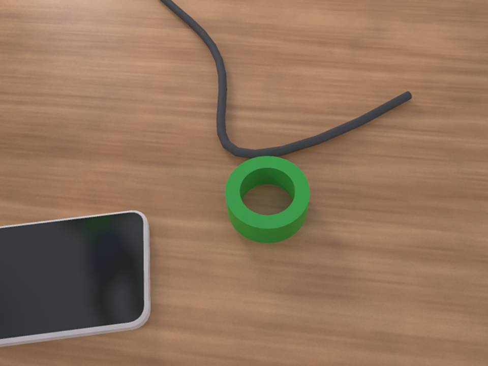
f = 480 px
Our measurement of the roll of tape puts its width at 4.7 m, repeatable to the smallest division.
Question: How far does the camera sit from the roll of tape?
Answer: The roll of tape sits about 29.2 cm away.

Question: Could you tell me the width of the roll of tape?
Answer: Roughly 4.7 cm. The 4.7 m figure must have the wrong number or unit.

